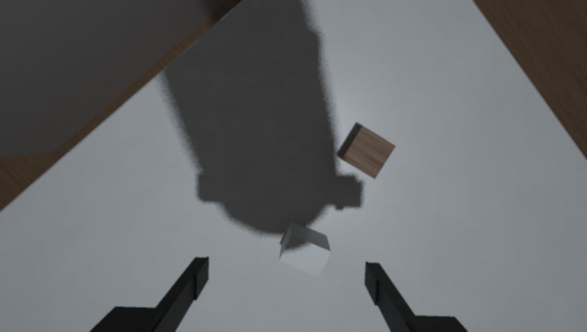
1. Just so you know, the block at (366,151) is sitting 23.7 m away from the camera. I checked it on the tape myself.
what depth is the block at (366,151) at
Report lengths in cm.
23.7 m can't be right. It looks like about 23.7 cm.
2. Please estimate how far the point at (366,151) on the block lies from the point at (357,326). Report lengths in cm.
About 15.1 cm.
